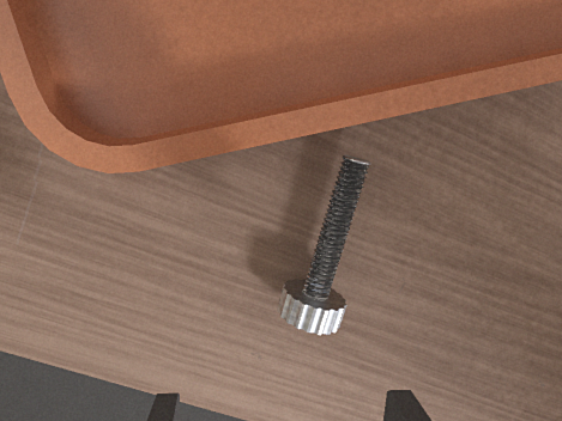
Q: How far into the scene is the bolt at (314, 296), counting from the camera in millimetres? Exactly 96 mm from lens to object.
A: 96 mm
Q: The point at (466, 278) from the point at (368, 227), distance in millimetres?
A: 29 mm
